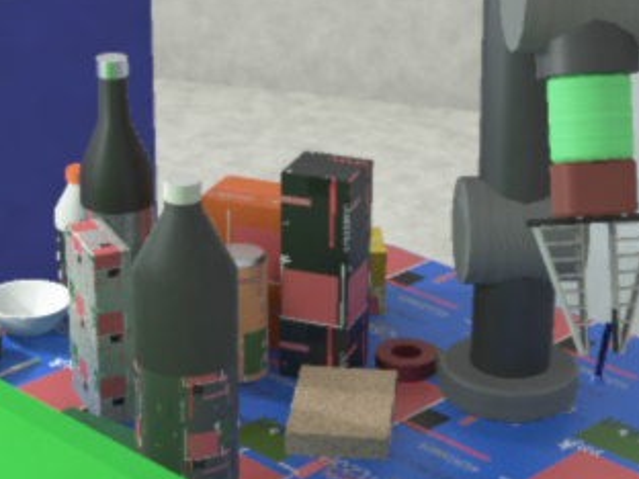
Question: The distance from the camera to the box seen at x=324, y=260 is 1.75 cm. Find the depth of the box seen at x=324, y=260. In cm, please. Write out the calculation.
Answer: 1.75 cm can't be right, so I'll go by the picture.
Actual size: about 20.9 cm
Endpoints: (326, 154), (326, 365)
Size in pixels = 365 - 154 = 211 px
Focal length: about 1790 px
Distance from the camera = focal length * actual size / size in pixels = 1790 * 20.9 / 211 = 177.3 cm
